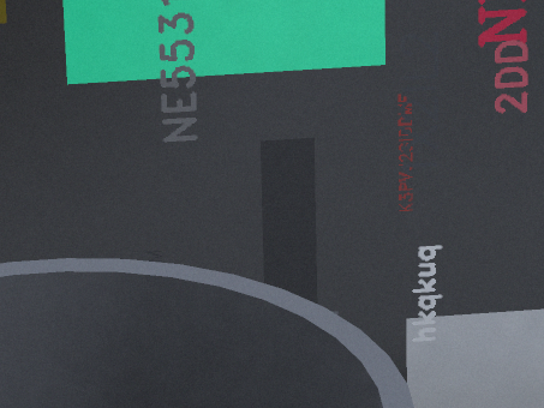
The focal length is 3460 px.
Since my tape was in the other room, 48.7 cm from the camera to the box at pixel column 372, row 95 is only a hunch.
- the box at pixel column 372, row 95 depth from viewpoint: 48.9 cm
